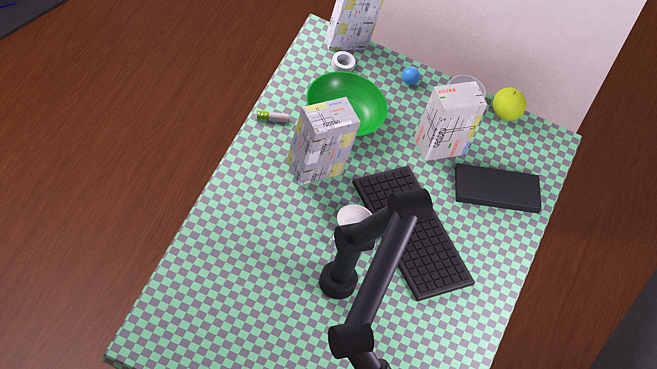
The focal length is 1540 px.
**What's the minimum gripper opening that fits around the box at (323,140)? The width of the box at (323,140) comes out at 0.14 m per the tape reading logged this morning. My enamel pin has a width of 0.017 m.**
0.14 m

